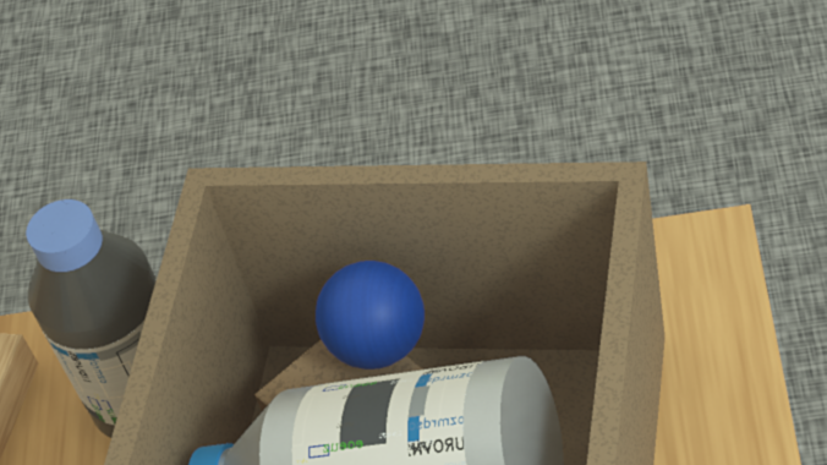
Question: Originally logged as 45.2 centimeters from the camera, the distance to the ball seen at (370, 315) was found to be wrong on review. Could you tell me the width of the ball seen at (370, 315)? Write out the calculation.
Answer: Depth ≈ 77.9 cm
Edges: (316, 315), (423, 315)
Apparent size = 423 - 316 = 107 px
Focal length ≈ 1820 px
Physical size = depth × apparent size / focal length = 77.9 × 107 / 1820 = 4.6 cm
